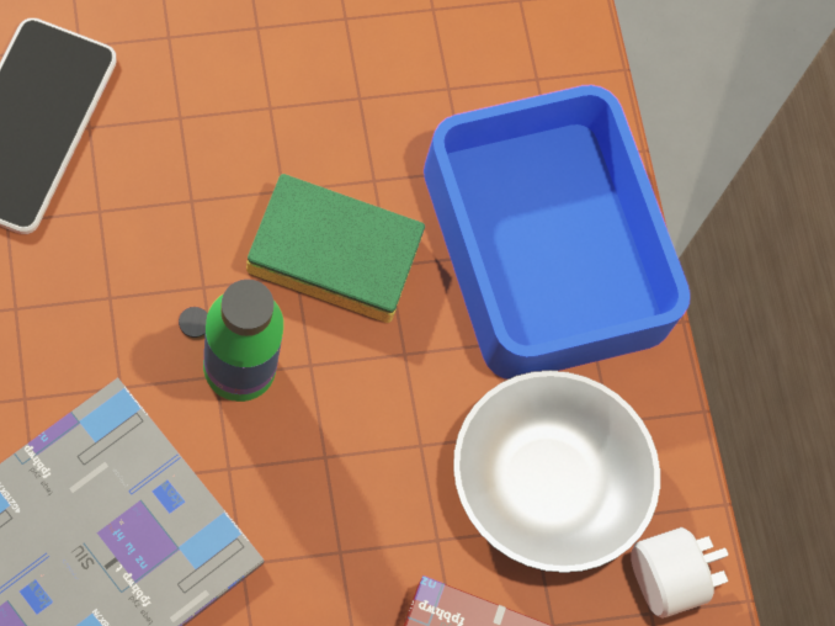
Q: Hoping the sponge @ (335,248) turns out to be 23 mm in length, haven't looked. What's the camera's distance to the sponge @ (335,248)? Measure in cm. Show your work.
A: Physical span: about 9.7 cm
Edges: (261, 221), (407, 273)
Apparent span = sqrt((407 - 261)^2 + (273 - 221)^2) = 155 px
Focal length: about 1970 px
Distance = focal length * physical span / apparent span = 1970 * 9.7 / 155 = 123.3 cm
